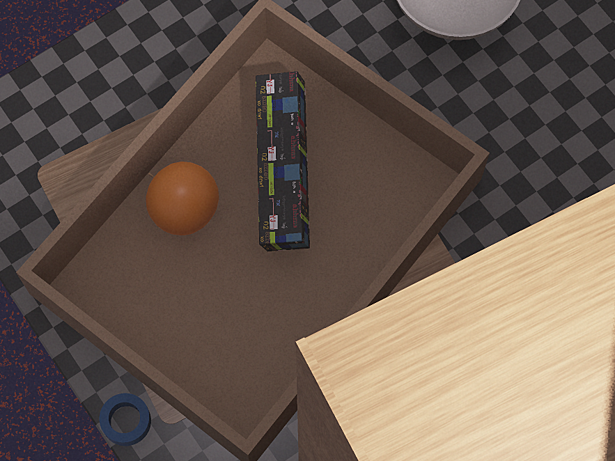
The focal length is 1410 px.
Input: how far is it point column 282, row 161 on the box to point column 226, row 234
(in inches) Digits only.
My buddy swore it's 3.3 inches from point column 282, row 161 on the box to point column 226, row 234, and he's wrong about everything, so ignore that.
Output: 4.1
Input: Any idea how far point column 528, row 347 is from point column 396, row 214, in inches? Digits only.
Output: 26.7
